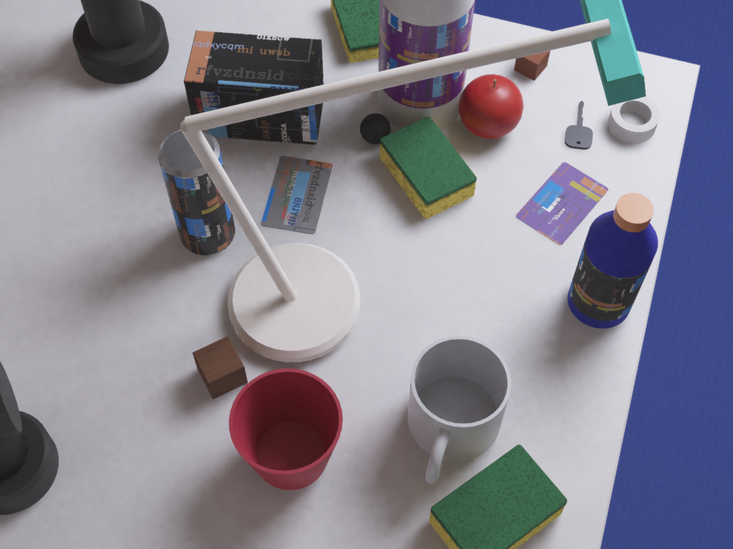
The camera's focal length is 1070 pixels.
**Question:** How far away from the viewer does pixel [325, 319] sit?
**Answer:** The depth is 96.3 cm.

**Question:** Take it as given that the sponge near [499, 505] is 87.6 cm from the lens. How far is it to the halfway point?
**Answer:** It works out to 43.8 cm.

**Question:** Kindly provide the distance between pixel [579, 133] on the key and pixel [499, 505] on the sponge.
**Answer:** Straight line: 42.4 cm.

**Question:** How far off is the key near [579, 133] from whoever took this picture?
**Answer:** That's 110.9 cm.

